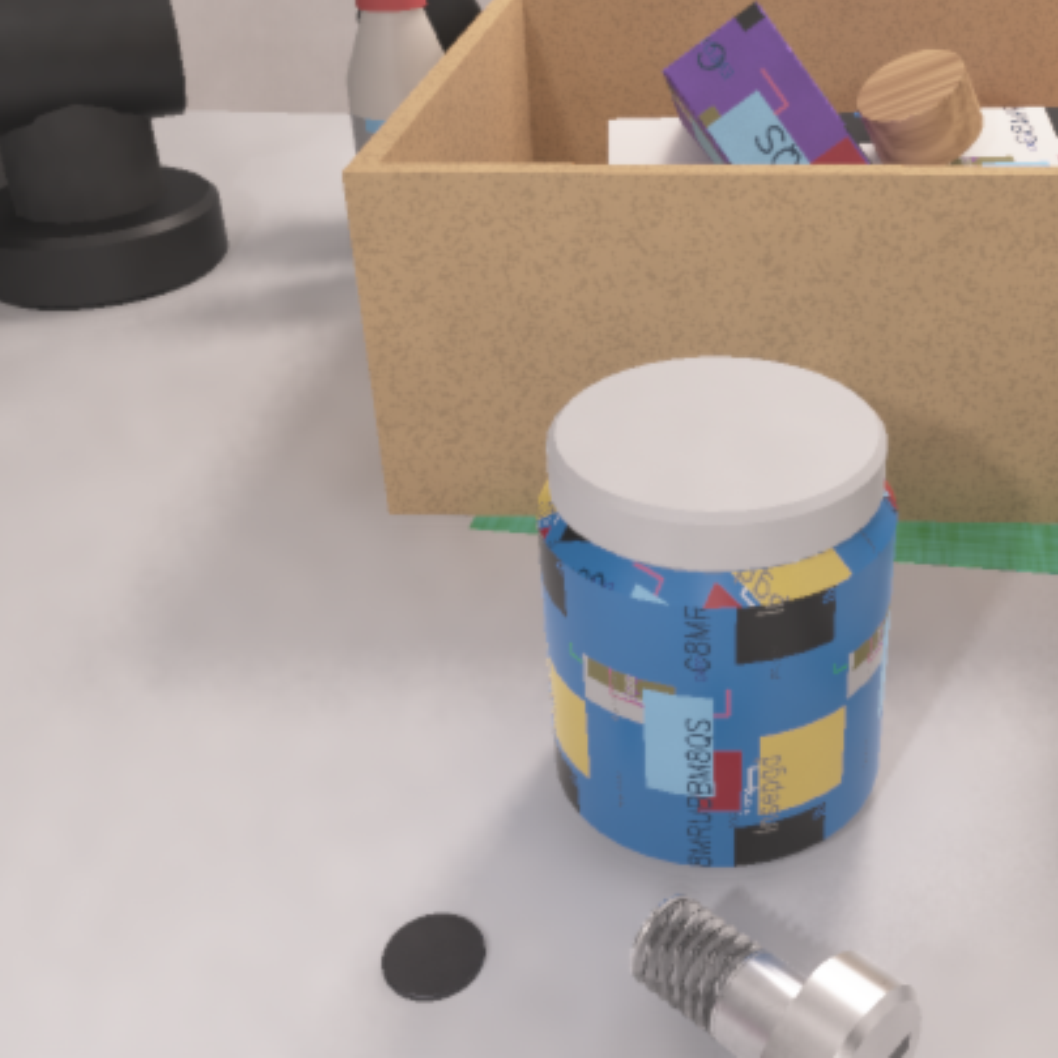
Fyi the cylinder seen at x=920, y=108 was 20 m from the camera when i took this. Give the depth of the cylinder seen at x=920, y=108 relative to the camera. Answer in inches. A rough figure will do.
It looks closer to 20 inches, so I'd double-check that 20 m.
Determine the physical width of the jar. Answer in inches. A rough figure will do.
About 3 inches.
